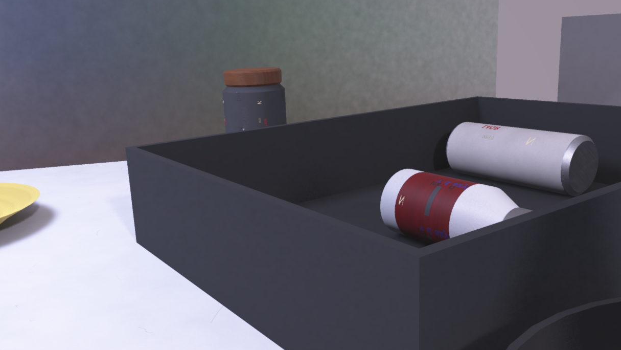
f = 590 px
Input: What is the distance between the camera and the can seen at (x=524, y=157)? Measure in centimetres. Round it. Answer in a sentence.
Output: The can seen at (x=524, y=157) sits about 53 cm away.
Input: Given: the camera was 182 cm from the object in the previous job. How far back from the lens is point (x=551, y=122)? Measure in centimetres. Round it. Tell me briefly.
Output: Roughly 59 cm from the viewpoint.
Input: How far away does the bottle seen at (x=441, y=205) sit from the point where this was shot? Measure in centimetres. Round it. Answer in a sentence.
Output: The depth is 38 cm.
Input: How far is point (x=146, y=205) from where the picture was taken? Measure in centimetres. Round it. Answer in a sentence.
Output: I'd say 42 cm.
